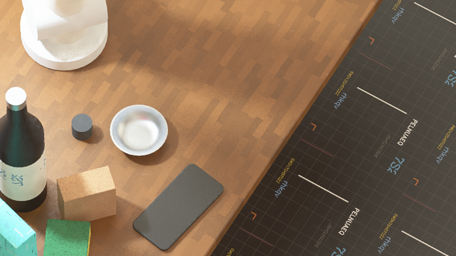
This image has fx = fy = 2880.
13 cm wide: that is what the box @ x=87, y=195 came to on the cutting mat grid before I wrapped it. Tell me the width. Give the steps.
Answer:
Physical size = 13.0 cm (given)
Answer: 13.0 cm
